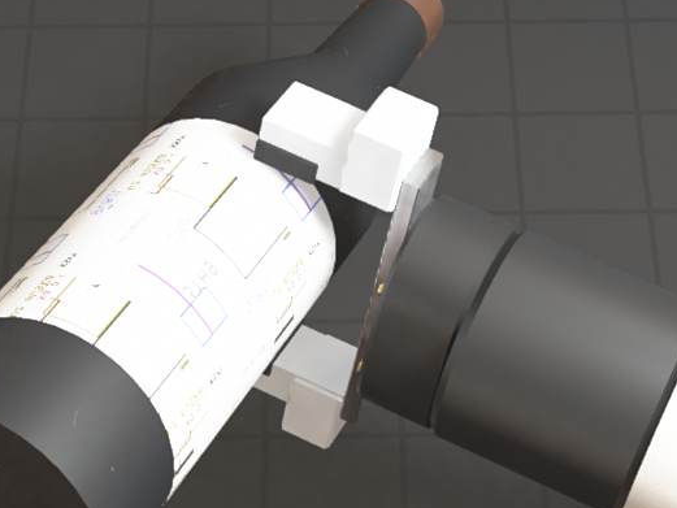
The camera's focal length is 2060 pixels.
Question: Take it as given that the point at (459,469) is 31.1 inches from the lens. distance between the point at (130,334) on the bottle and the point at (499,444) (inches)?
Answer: 4.9

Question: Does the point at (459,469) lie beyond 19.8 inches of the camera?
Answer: yes

